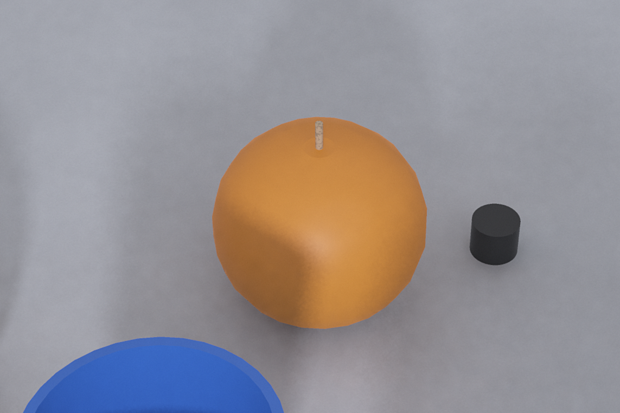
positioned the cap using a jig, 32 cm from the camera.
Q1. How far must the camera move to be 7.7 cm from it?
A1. 24.3 cm

